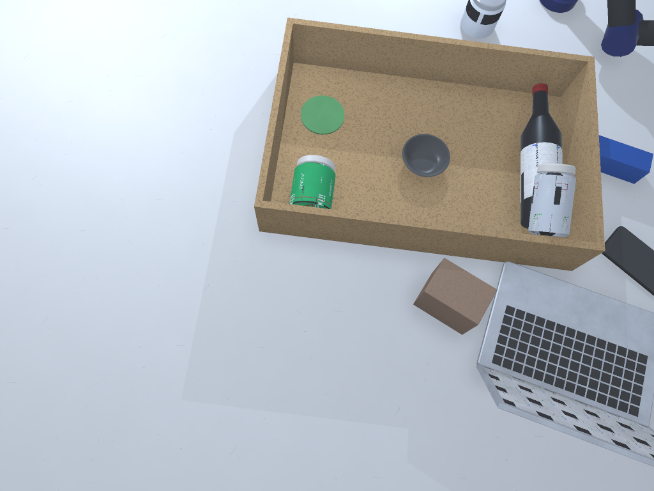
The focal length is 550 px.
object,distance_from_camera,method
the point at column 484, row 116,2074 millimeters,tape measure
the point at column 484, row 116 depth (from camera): 2074 millimeters
